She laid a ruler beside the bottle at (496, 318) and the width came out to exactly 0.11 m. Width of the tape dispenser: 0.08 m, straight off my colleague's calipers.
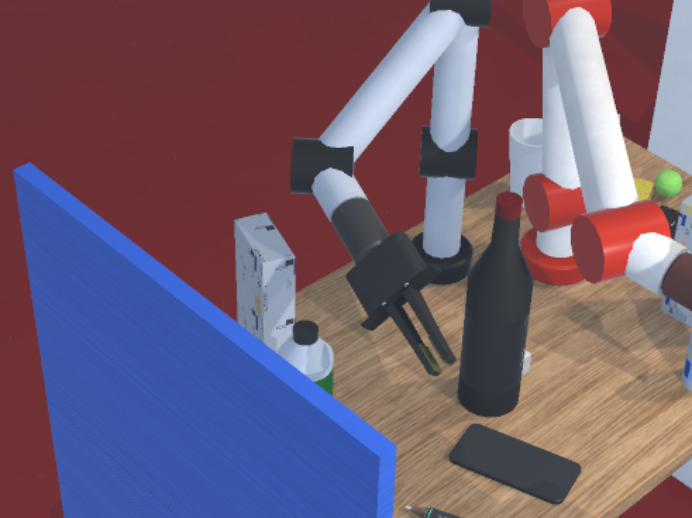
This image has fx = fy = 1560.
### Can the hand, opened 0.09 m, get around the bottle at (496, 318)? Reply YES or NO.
NO

